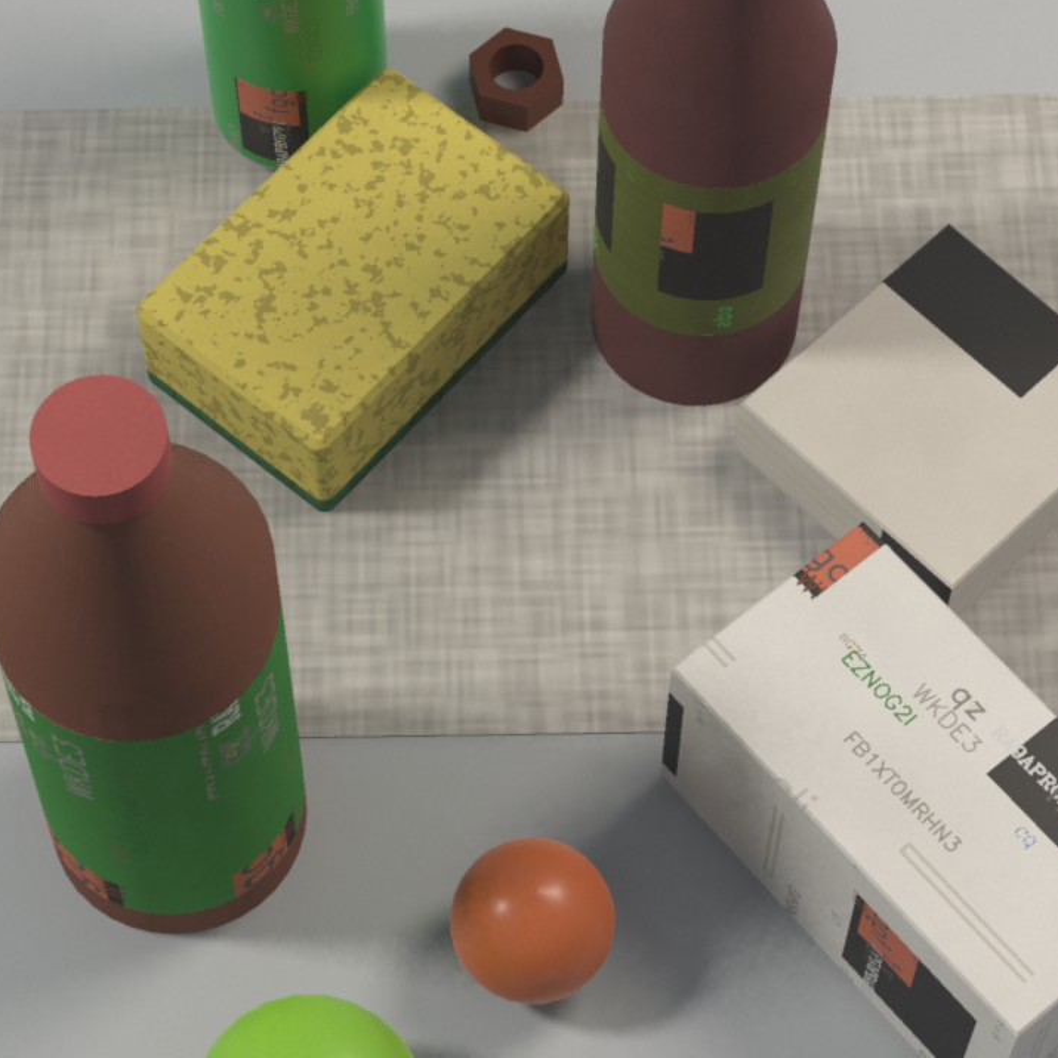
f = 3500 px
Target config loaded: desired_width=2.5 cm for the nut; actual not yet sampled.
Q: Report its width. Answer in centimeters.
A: That'd be about 2.8 cm.
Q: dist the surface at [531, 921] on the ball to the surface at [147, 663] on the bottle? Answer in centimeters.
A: ~14.8 cm
